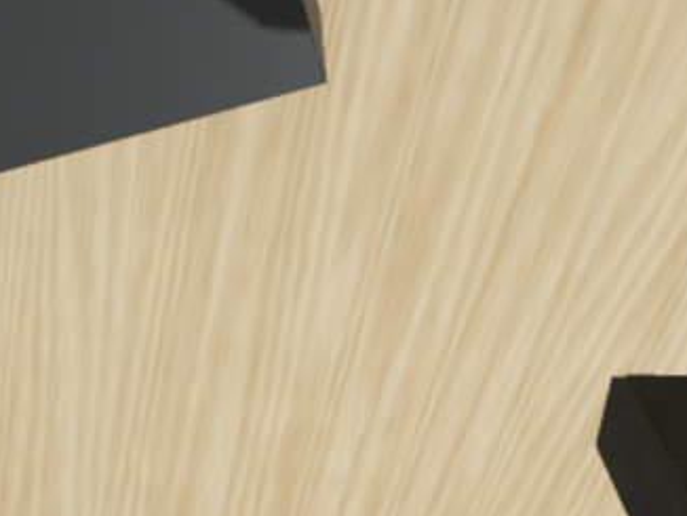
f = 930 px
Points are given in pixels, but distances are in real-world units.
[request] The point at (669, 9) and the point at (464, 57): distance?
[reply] 4 cm or so.
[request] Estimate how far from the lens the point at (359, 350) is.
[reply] Approximately 23.1 cm.
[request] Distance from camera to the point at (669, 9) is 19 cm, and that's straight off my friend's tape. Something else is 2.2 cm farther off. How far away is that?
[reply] Going by the figure you gave, it's 21.2 cm.
